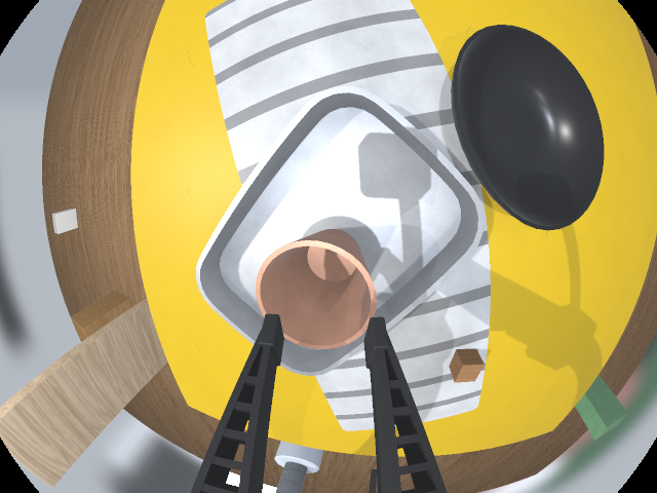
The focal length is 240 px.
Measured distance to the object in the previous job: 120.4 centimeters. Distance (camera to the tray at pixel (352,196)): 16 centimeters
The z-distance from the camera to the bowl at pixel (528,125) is 11.9 centimeters.
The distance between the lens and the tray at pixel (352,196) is 16 centimeters.
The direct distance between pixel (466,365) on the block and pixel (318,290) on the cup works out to 14.5 centimeters.
